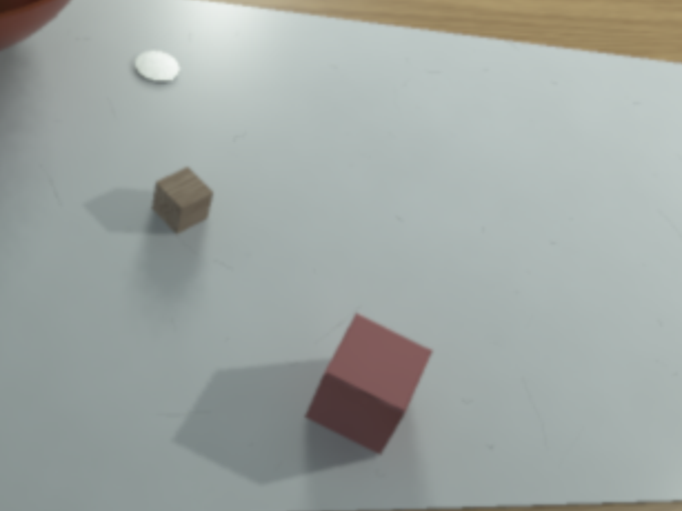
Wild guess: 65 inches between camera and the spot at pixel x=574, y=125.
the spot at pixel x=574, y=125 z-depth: 25 inches.
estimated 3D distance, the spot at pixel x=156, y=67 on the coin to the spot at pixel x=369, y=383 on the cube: 9 inches.
